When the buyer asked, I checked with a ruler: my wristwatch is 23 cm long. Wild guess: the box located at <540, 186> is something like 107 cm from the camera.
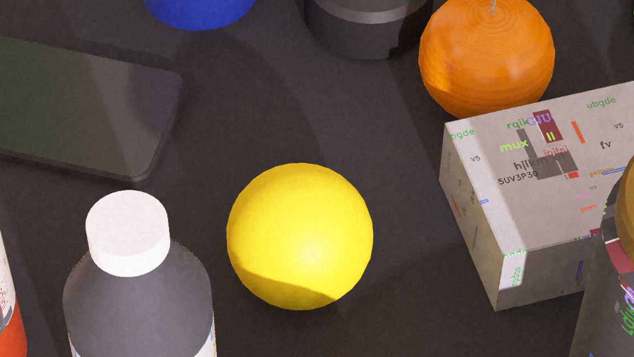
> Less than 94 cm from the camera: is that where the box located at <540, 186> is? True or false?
true
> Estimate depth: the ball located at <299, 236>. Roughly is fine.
72 cm
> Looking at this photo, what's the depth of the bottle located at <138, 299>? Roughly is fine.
61 cm
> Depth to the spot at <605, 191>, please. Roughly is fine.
75 cm
